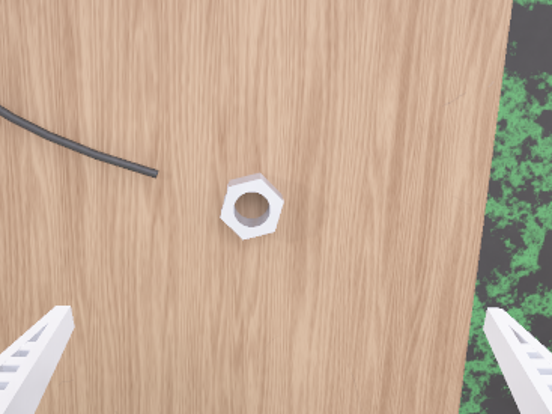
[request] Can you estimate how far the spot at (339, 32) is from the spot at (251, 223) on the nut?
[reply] 143 millimeters
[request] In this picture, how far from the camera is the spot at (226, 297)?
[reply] 417 millimeters
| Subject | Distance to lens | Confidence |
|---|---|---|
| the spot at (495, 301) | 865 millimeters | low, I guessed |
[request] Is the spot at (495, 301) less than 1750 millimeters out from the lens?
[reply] yes
